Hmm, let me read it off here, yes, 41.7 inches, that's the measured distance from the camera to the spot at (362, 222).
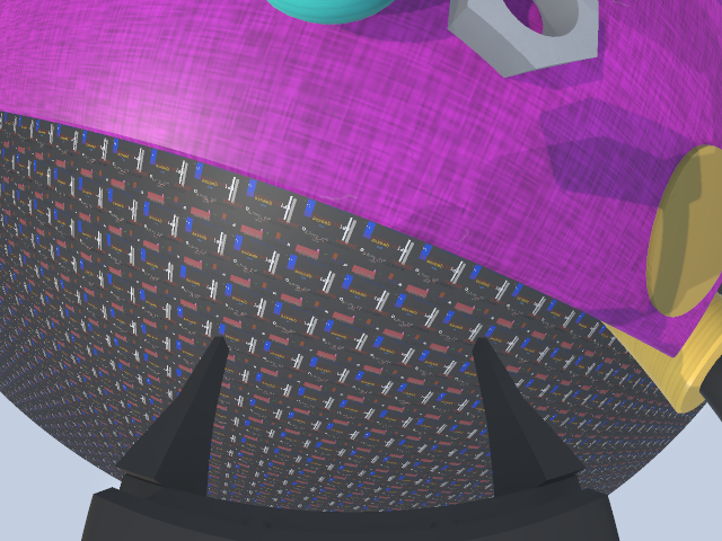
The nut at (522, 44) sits 2.1 inches from the camera.
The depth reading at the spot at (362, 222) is 41.7 inches.
